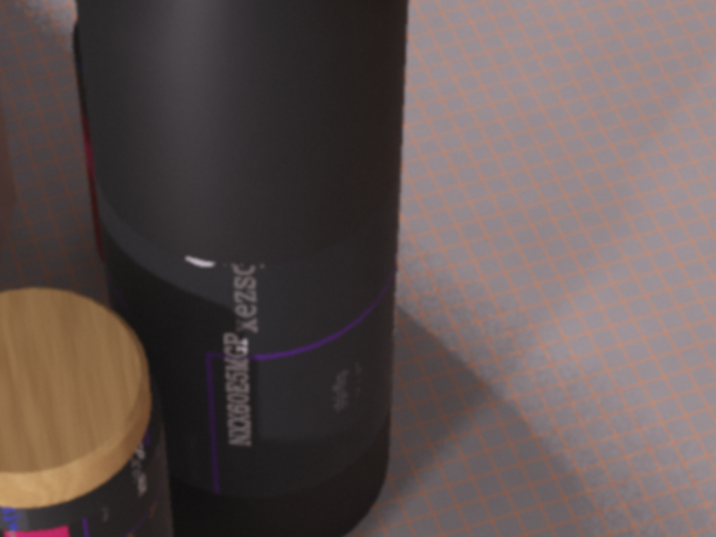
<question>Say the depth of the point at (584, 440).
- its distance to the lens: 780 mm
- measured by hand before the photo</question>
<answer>780 mm</answer>
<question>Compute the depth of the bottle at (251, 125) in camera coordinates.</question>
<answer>580 mm</answer>
